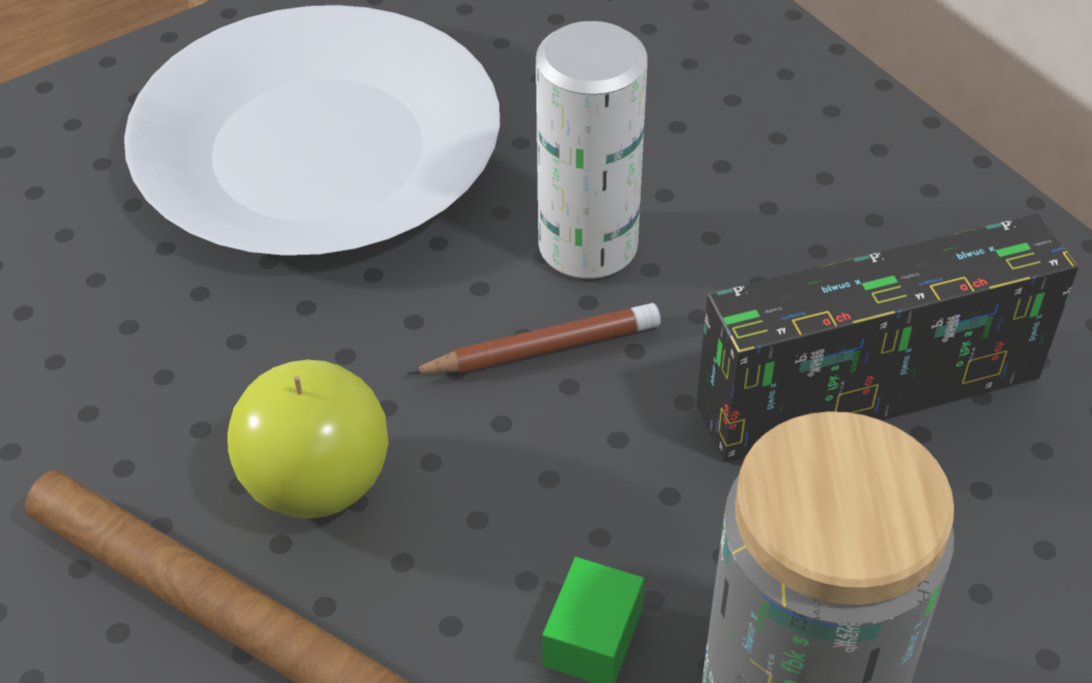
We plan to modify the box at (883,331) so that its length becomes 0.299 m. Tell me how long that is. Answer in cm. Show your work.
Depth ≈ 75.9 cm
Endpoints: (699, 382), (1072, 283)
Size in pixels = √((1072 − 699)² + (382 − 283)²) = 386 px
Focal length ≈ 1610 px
Physical size = depth × size in pixels ÷ focal length = 75.9 × 386 ÷ 1610 = 18.2 cm
